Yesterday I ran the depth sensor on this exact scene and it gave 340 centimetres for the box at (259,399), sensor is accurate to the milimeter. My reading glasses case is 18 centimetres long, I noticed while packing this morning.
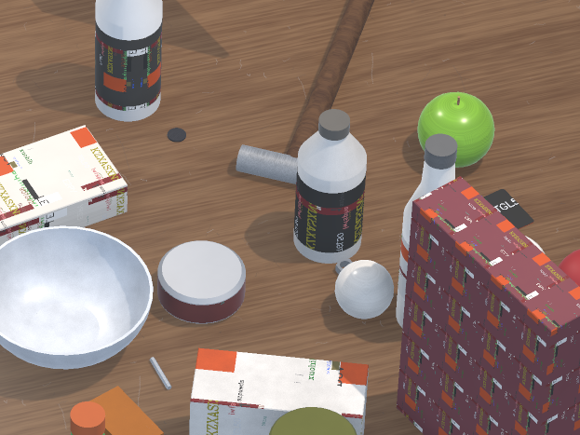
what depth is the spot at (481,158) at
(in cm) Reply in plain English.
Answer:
The depth is 370 centimetres.
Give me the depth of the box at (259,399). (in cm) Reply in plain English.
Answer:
The stated value is 340 centimetres.
